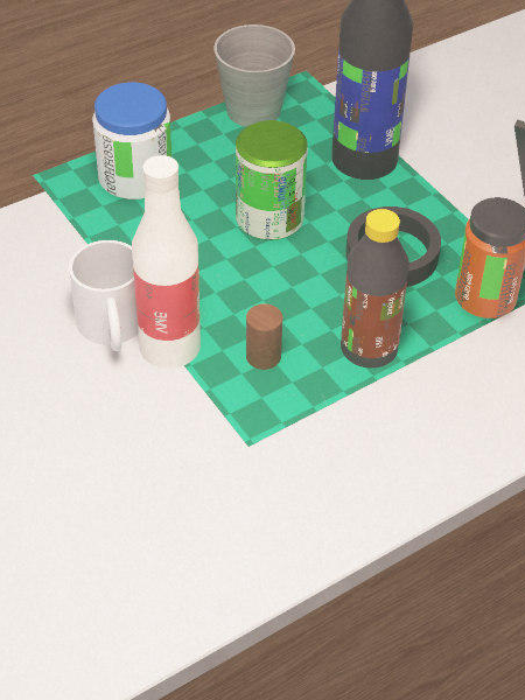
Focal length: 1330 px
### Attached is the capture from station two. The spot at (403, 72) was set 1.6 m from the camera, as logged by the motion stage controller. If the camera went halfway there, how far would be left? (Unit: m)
0.8 m

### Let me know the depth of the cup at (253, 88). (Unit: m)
1.7 m

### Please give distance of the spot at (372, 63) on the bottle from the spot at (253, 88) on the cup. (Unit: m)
0.2 m

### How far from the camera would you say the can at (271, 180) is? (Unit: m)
1.6 m

